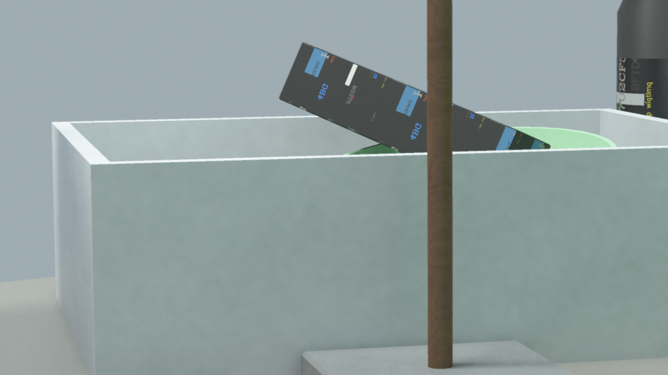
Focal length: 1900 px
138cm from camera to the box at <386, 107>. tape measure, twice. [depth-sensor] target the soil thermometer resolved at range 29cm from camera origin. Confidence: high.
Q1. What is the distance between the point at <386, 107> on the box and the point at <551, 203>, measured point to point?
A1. 21cm.

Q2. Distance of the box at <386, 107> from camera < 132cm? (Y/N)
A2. N.

